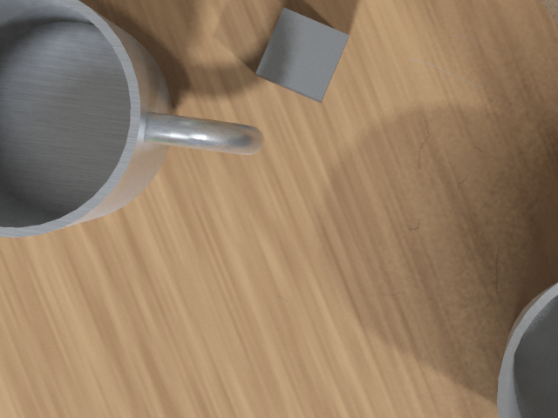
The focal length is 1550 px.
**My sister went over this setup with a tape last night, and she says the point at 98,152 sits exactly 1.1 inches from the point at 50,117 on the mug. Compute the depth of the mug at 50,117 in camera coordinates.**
28.6 inches

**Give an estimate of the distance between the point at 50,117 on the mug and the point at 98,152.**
1.1 inches

